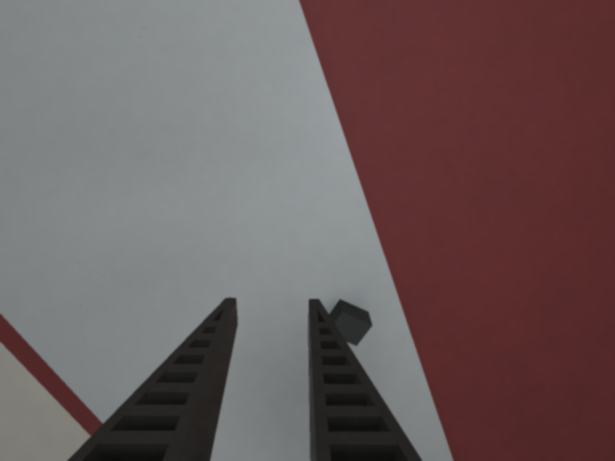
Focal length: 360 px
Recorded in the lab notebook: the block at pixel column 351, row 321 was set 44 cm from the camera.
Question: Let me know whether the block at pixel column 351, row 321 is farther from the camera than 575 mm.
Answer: No

